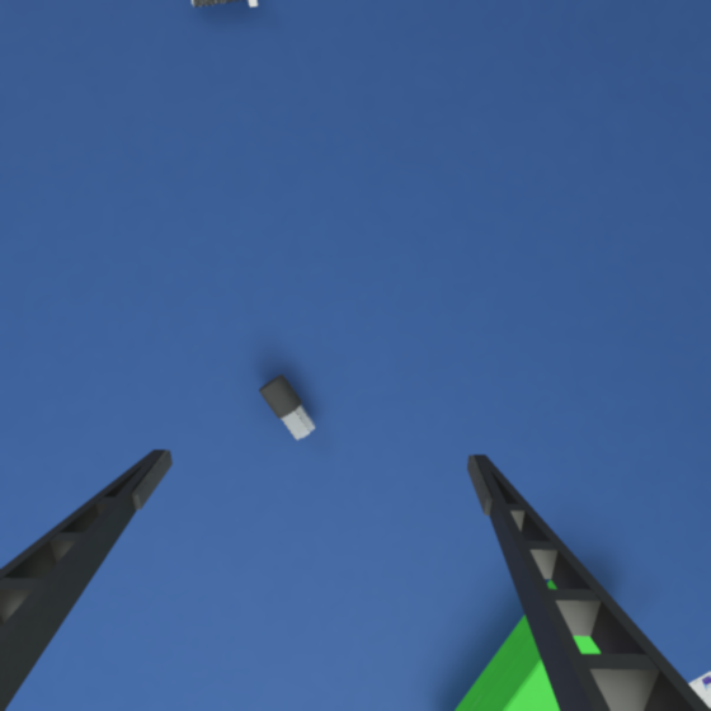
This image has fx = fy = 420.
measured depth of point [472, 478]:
0.099 m
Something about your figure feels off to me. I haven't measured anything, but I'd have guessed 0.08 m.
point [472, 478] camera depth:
0.099 m
